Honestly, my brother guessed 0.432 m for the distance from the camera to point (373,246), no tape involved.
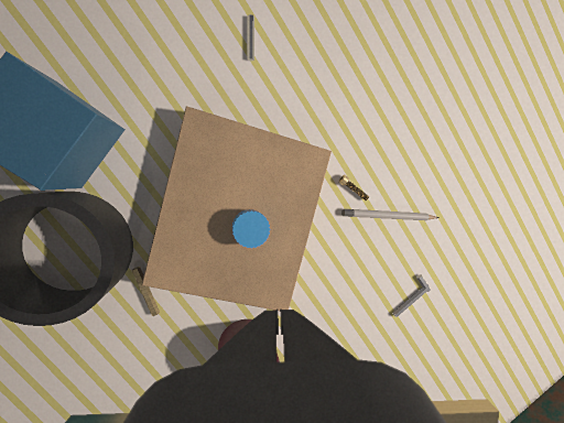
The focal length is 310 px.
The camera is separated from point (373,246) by 0.312 m.
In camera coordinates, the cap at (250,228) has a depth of 0.245 m.
